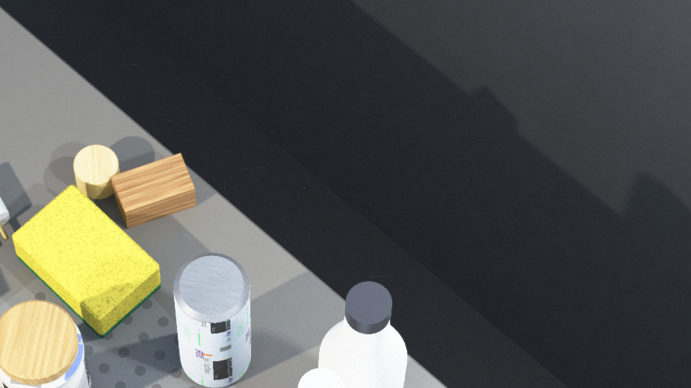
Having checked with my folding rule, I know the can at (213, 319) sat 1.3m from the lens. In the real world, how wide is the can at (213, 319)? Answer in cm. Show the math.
Distance from the camera = 130.0 cm (your figure)
Edge pixels: (176, 321), (249, 319)
Apparent size = sqrt((249 - 176)^2 + (321 - 319)^2) = 73 px
Focal length ≈ 2210 px
Real size = distance from the camera * apparent size / focal length = 130.0 * 73 / 2210 = 4.3 cm
